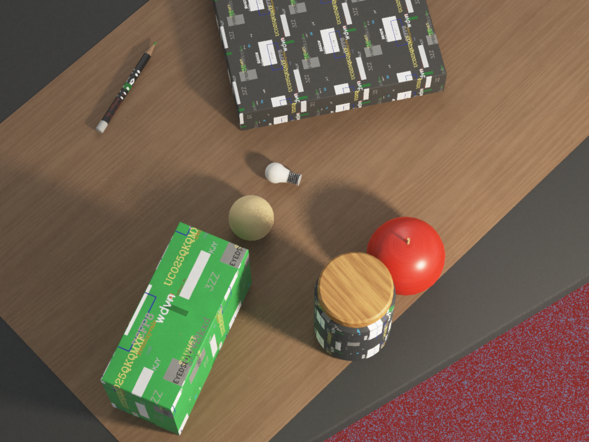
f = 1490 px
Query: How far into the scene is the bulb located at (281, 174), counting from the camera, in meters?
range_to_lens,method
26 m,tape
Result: About 1.42 m, going by the photo. Is 26 m a typo?
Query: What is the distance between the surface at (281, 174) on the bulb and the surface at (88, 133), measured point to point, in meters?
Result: ~0.2 m.
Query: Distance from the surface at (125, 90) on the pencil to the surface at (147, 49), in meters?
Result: ~0.05 m.
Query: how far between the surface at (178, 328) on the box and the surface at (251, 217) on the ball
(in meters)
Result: ~0.14 m.
